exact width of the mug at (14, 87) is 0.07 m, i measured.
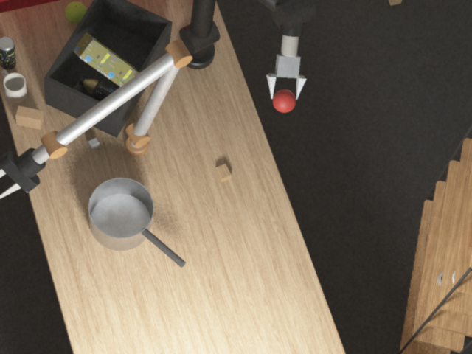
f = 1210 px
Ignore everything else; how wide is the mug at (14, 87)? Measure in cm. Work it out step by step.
Actual span = 7.0 cm, as given
So the width is 7.0 cm.
